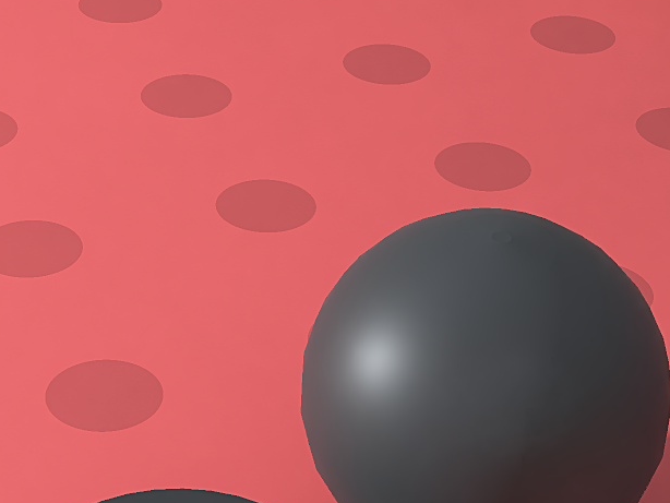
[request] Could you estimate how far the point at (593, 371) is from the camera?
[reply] roughly 26.5 centimeters
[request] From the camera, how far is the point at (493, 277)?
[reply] roughly 26.7 centimeters
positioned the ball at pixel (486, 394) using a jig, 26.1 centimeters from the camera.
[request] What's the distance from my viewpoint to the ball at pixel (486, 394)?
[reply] 26.1 centimeters
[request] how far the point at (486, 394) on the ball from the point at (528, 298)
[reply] roughly 1.5 centimeters
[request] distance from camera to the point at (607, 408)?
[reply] roughly 26.6 centimeters
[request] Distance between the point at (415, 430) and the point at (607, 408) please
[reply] roughly 2.7 centimeters
